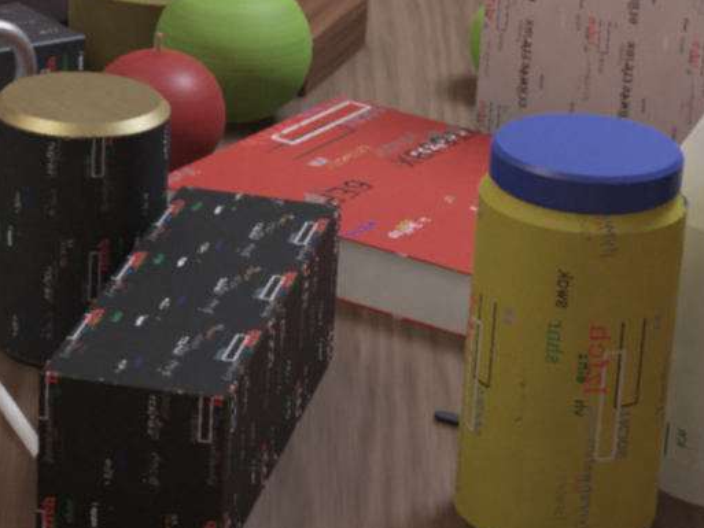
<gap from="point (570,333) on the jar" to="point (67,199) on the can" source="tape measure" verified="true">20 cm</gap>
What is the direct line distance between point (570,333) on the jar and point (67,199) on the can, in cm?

20 centimetres

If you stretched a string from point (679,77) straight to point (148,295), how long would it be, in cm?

31.9 centimetres

